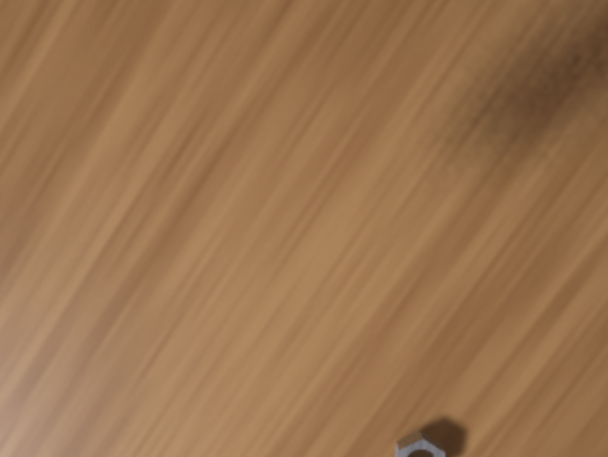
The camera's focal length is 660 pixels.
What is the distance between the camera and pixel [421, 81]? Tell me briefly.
Around 6.9 inches.
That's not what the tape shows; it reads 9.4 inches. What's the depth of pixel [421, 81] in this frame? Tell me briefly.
9.4 inches.
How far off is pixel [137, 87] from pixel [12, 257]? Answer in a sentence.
I get 3.2 inches.
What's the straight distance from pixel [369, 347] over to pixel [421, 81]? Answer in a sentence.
It comes to 3.9 inches.
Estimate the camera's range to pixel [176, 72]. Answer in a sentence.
The depth is 9.5 inches.
